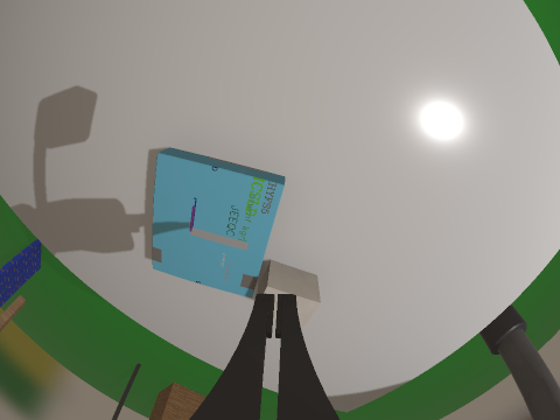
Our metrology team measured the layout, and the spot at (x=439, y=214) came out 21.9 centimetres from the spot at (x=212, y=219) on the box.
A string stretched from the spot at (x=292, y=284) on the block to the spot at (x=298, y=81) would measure 17.8 centimetres.
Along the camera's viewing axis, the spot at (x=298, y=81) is 18.7 centimetres out.
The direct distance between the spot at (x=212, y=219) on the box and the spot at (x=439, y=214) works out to 21.9 centimetres.
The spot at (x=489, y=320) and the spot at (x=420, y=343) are 13.5 centimetres apart.
